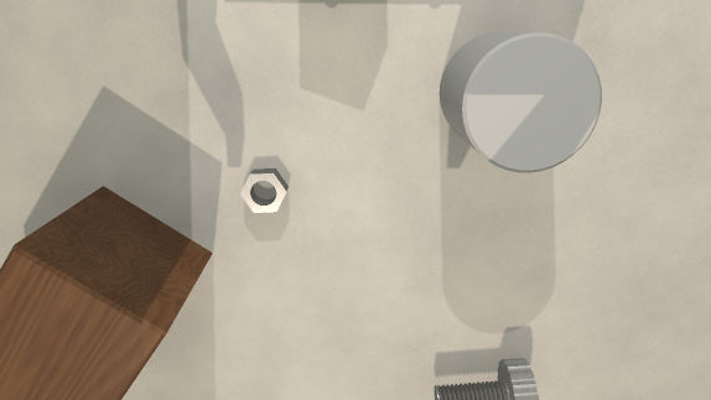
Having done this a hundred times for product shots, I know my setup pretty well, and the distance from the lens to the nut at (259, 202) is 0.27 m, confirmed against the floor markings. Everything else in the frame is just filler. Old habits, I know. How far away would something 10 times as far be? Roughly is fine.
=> 2.7 m
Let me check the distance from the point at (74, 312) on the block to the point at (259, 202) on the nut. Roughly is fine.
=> around 0.1 m
